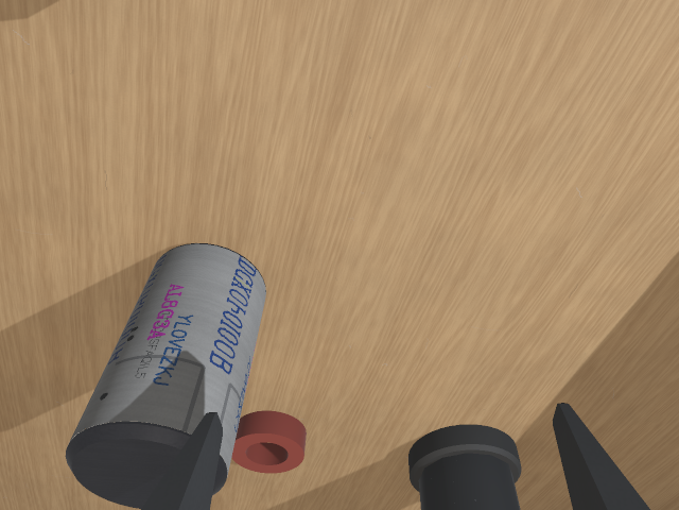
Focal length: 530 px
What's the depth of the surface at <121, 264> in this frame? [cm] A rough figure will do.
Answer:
Around 32 cm
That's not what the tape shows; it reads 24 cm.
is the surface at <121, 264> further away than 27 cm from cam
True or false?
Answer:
False
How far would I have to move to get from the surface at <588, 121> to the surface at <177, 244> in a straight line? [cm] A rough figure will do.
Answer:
Around 17 cm
